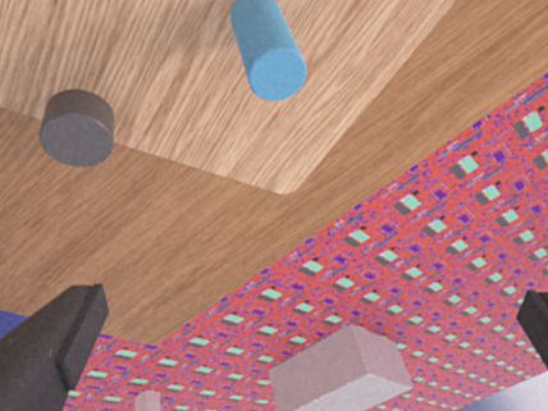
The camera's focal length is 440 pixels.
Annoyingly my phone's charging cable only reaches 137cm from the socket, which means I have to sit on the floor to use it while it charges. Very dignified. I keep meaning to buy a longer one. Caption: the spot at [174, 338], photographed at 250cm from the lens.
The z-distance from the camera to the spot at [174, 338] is 250cm.
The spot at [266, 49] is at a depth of 21cm.
